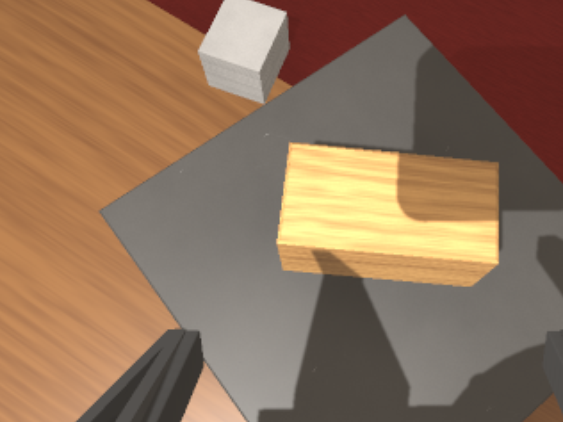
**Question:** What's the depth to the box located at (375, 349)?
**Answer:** It's 0.219 meters away.

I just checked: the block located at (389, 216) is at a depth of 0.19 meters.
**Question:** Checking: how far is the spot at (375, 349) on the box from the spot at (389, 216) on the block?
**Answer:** 0.055 meters

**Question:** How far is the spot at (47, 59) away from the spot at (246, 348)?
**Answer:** It comes to 0.243 meters.

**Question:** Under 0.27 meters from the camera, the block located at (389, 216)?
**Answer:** yep

